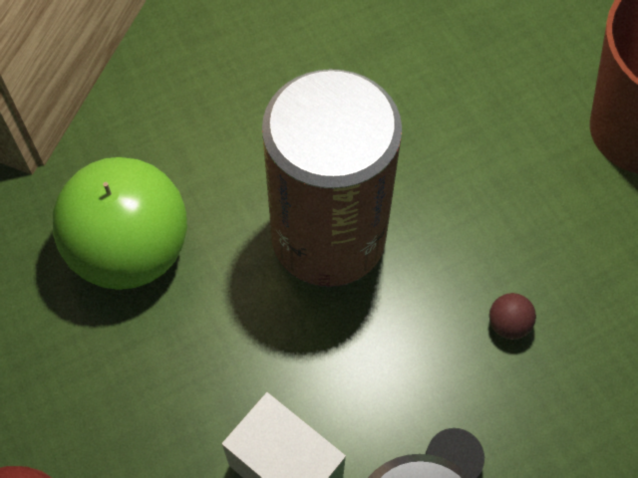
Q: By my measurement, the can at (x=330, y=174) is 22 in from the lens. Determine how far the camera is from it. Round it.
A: 22 in
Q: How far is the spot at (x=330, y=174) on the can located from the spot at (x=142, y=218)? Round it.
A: 6 in
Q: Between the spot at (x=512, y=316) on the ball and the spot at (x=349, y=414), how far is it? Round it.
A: 5 in
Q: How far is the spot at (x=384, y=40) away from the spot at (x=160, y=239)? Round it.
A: 10 in
